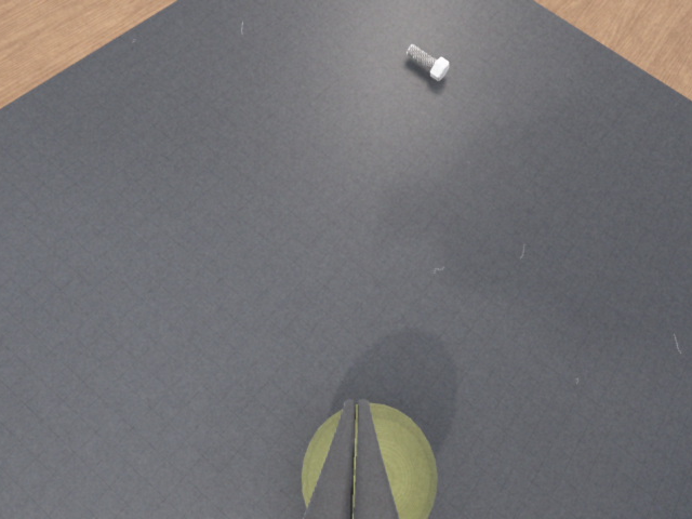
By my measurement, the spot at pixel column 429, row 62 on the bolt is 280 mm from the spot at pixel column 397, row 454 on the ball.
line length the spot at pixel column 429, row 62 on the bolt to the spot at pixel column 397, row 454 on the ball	280 mm.
